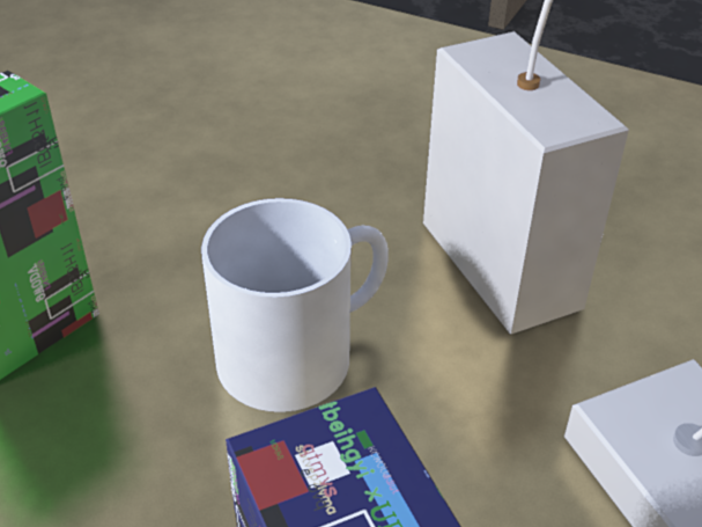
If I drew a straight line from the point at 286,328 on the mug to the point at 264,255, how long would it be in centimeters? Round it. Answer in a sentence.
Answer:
The vector from the point at 286,328 on the mug to the point at 264,255 has a length of 9 cm.
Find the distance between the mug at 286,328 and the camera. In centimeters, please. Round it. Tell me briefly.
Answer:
The depth of the mug at 286,328 is 53 cm.
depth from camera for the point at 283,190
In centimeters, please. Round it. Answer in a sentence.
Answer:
The distance from the camera to the point at 283,190 is 75 cm.
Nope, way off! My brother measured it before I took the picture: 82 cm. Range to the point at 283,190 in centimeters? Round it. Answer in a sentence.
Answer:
Measured from the camera, the point at 283,190 is 82 cm away.
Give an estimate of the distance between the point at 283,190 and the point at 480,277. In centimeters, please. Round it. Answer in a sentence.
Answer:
Going straight from the point at 283,190 to the point at 480,277 covers 21 cm.
